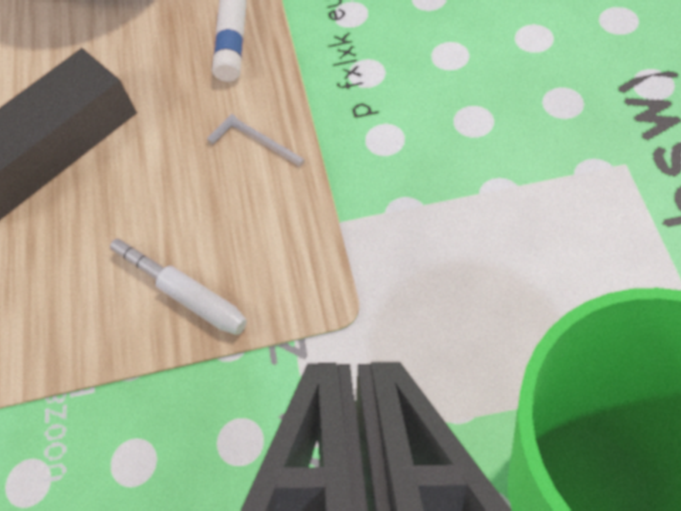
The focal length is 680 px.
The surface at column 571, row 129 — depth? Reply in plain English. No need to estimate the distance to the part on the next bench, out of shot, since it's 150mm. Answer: The camera sees the surface at column 571, row 129 at a depth of 307mm.
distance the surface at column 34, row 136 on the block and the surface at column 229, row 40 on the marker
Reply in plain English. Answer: Between the surface at column 34, row 136 on the block and the surface at column 229, row 40 on the marker, the distance is 101mm.
